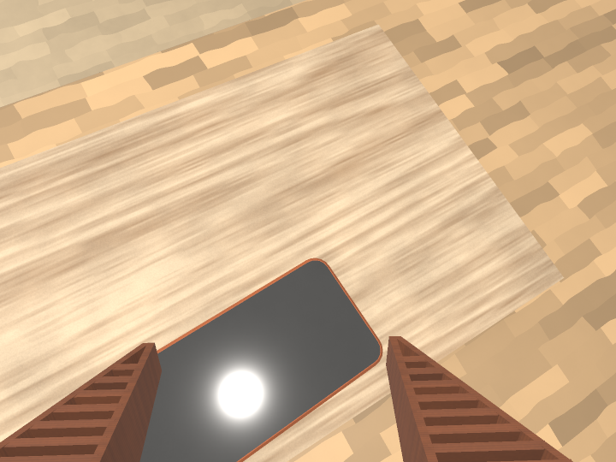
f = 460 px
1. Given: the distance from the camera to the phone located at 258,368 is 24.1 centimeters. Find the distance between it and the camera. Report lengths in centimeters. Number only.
24.1
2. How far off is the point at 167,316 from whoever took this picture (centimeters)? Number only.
25.1
